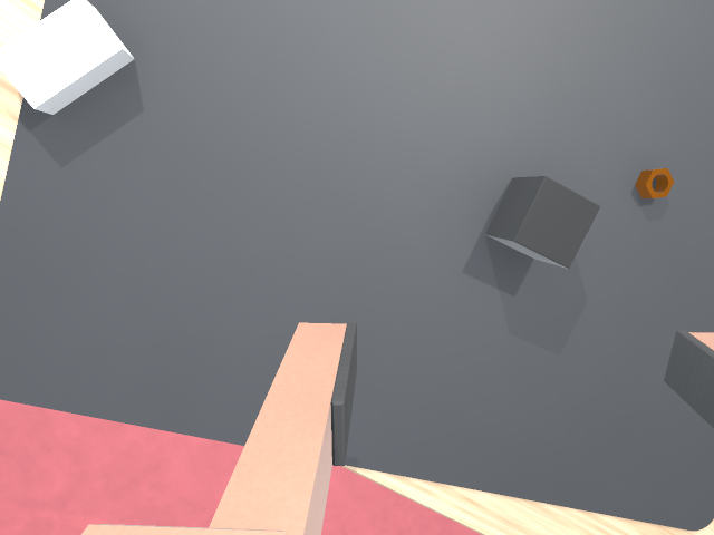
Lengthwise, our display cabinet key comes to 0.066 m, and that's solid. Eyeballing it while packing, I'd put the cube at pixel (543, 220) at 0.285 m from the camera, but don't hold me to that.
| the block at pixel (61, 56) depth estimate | 0.191 m |
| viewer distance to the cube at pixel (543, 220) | 0.212 m |
